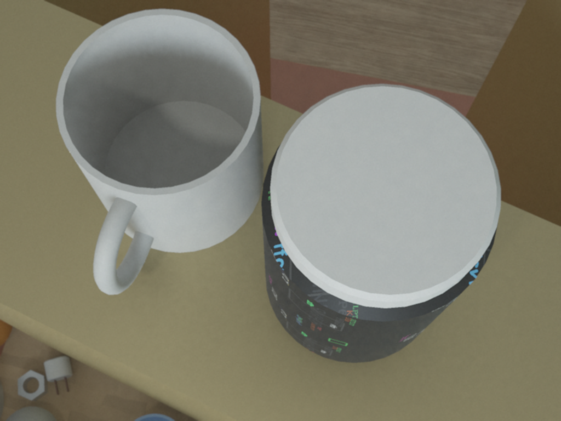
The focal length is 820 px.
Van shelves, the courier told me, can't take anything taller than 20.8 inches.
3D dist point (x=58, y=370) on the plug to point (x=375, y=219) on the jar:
31.7 inches
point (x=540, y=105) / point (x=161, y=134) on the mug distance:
12.6 inches
